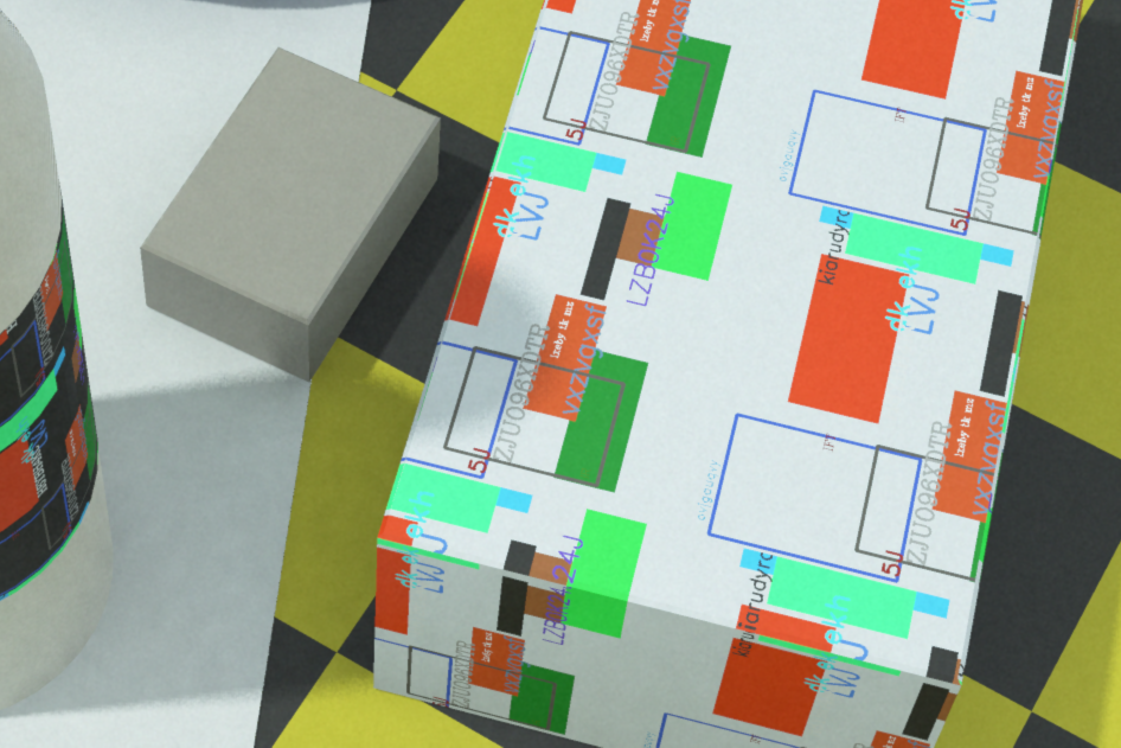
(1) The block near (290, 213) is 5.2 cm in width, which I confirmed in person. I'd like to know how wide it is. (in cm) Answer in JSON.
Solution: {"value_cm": 5.2}
